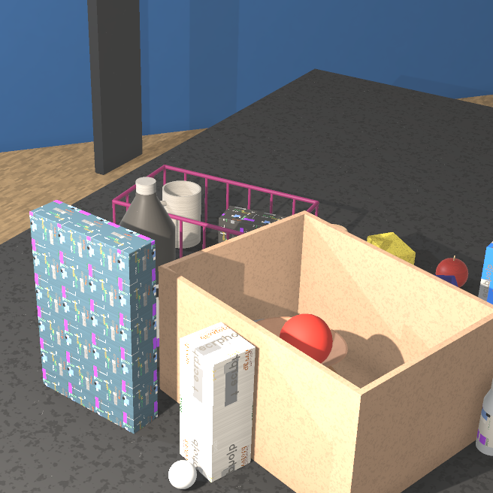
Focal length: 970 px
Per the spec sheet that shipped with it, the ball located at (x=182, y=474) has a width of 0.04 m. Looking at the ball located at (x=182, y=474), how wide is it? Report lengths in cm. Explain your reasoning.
True size ~ 4.0 cm (from the question)
Answer: 4.0 cm
